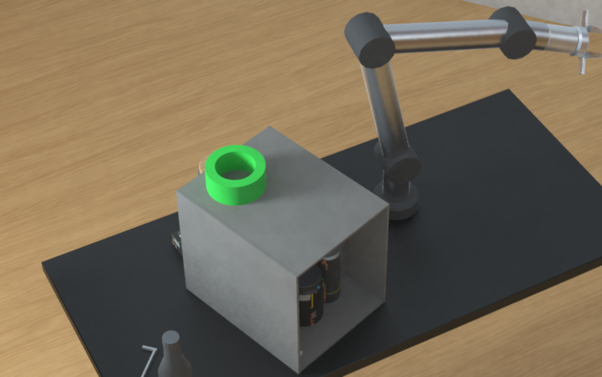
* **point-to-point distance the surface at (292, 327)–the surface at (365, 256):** 25 centimeters
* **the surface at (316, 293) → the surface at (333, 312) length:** 10 centimeters
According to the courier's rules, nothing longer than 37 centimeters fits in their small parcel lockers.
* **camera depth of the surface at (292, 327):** 261 centimeters
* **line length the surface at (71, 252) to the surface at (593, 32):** 115 centimeters
